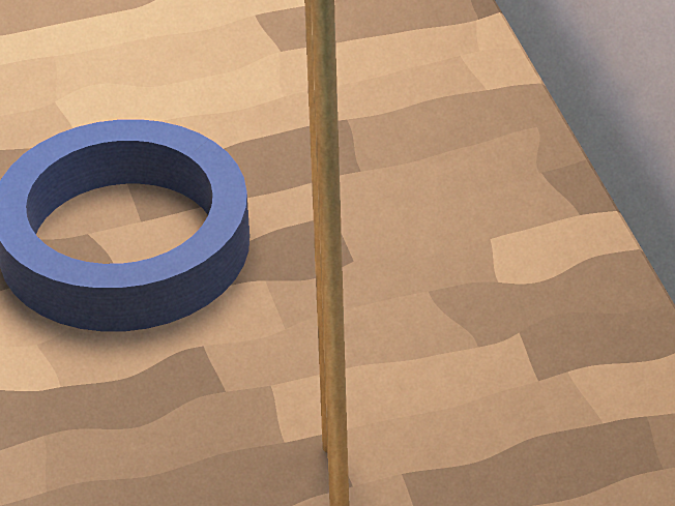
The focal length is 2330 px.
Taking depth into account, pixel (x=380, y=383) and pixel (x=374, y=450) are 1.4 inches apart.
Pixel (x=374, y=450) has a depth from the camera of 34.6 inches.
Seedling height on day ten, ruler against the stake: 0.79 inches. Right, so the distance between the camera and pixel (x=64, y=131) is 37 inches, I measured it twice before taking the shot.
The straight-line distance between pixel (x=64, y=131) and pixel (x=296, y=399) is 6.4 inches.
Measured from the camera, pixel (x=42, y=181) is 36.4 inches away.
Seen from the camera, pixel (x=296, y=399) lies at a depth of 33.8 inches.
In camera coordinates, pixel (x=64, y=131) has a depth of 37 inches.
